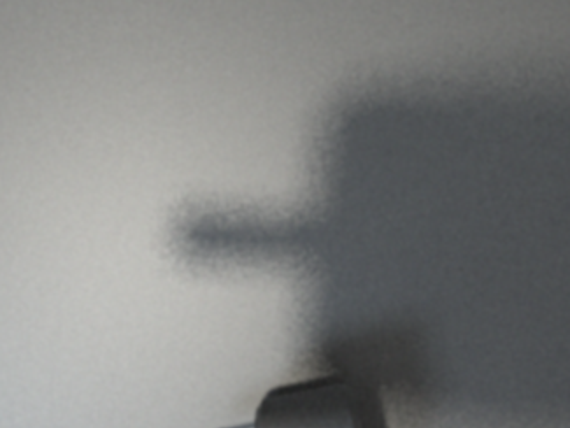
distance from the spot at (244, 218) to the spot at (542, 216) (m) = 0.079
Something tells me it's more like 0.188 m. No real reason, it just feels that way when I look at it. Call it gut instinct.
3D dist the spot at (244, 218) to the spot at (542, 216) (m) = 0.079
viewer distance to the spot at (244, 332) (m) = 0.227
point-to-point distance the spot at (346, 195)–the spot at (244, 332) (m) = 0.047
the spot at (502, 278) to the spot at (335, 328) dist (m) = 0.046
